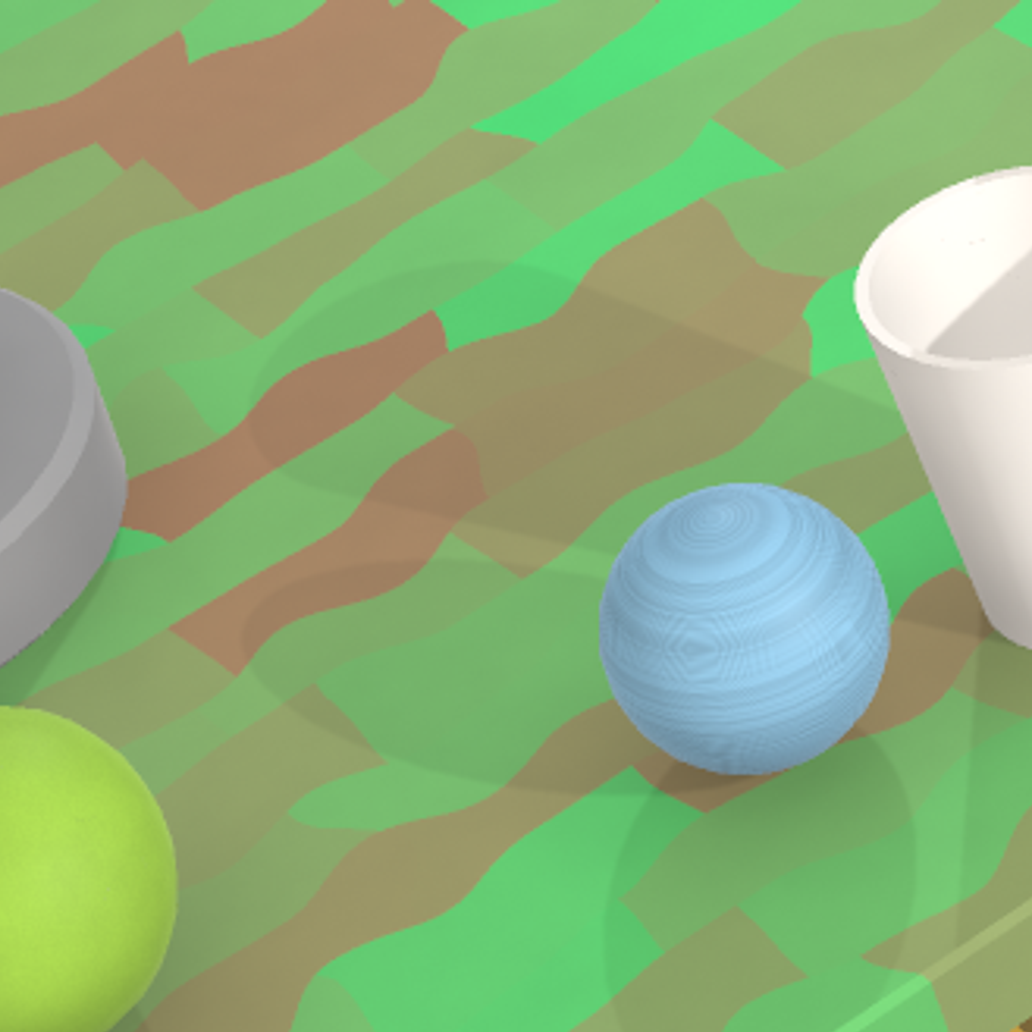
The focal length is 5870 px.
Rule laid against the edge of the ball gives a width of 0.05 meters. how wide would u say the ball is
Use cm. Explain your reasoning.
Actual size ≈ 5.0 cm, as given
No estimate is needed, so the answer is 5.0 cm.
